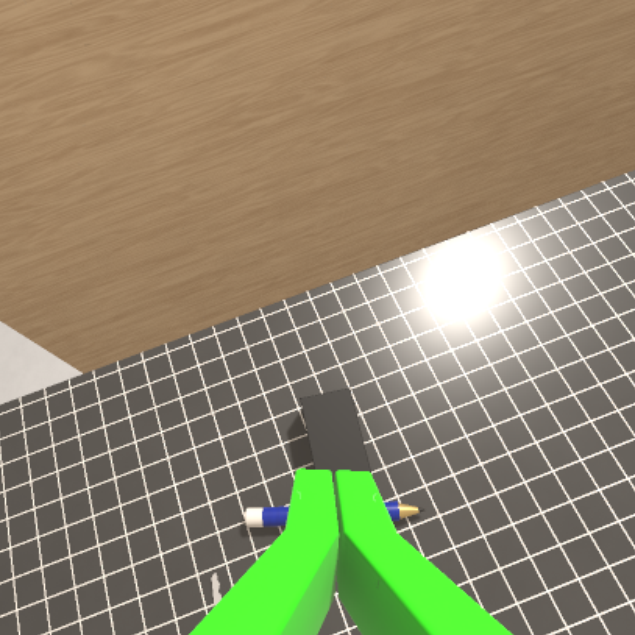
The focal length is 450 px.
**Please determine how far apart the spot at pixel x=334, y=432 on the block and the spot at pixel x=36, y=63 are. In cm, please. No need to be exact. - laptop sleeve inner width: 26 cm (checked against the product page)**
A string stretched from the spot at pixel x=334, y=432 on the block to the spot at pixel x=36, y=63 would measure 48 cm.

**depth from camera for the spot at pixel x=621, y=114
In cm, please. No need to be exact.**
The depth of the spot at pixel x=621, y=114 is 97 cm.

